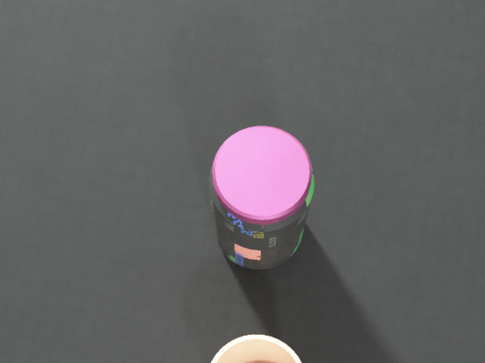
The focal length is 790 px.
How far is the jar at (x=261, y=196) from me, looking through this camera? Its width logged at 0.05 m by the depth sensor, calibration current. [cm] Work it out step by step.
True size = 5.0 cm (from the question)
Edges: (211, 197), (311, 197)
Apparent size = 311 - 211 = 100 px
Depth = focal length × true size / apparent size = 790 × 5.0 / 100 = 39.5 cm
